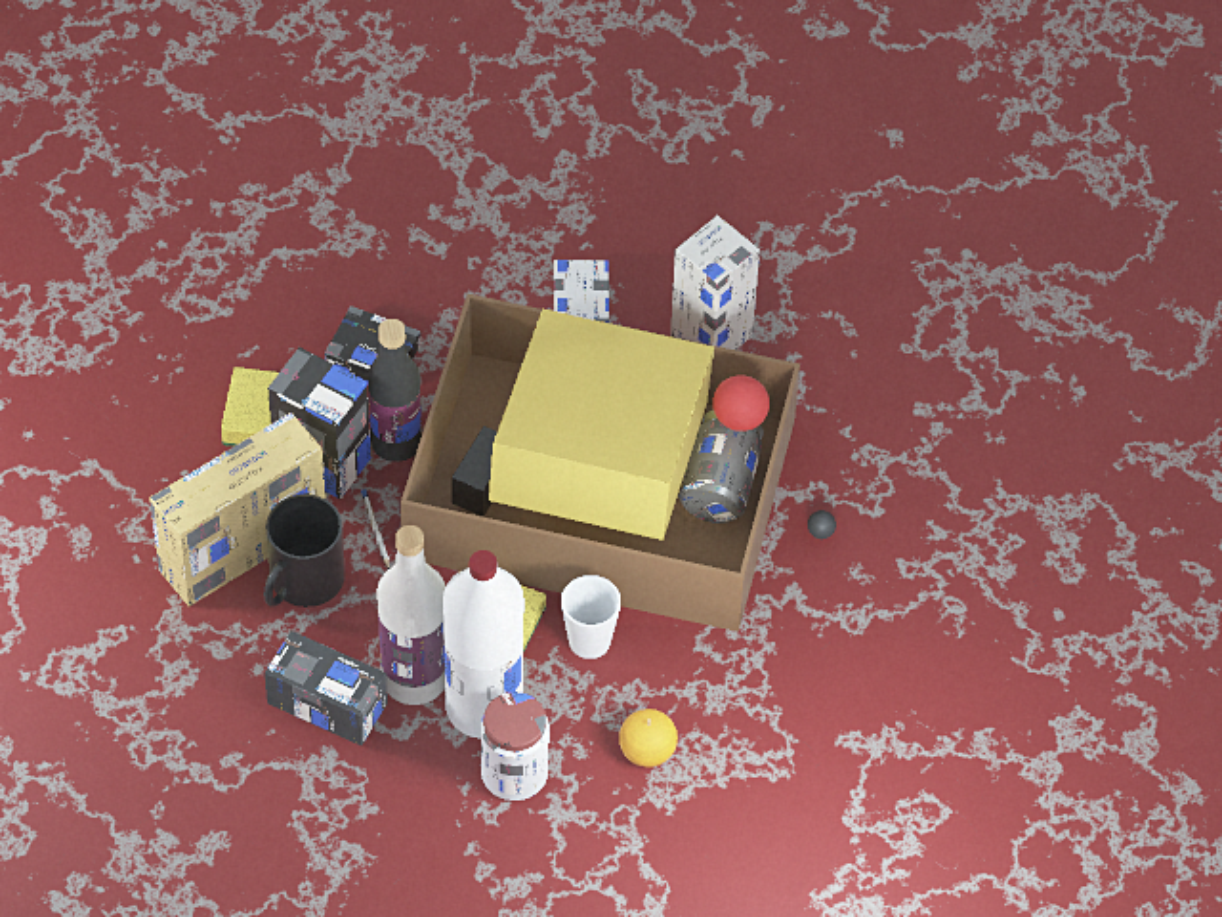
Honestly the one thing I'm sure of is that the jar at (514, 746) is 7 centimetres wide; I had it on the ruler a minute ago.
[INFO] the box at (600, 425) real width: 21 centimetres
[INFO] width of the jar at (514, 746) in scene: 7 centimetres
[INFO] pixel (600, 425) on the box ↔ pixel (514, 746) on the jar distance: 40 centimetres
